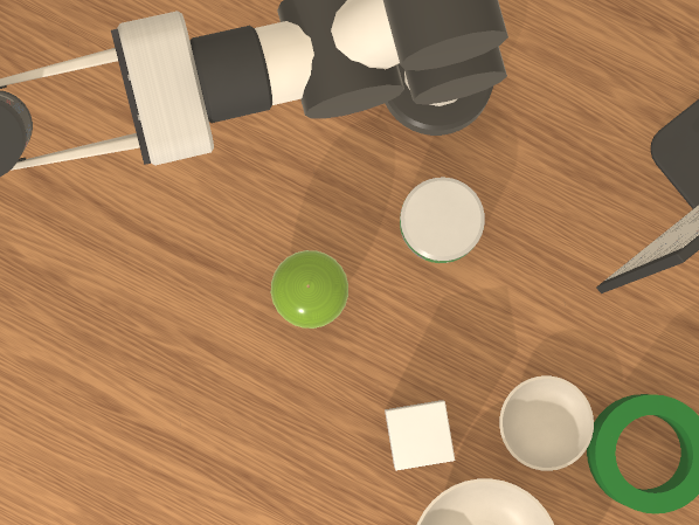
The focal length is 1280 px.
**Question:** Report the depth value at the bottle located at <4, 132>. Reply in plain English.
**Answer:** Depth: 96.7 cm.

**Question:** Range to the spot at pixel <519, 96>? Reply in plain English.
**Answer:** Approximately 133.8 cm.

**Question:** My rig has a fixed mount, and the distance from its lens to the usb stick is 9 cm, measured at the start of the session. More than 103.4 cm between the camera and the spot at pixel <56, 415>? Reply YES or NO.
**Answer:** YES

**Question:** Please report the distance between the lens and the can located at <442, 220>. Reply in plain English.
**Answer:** It's about 129.1 cm away.

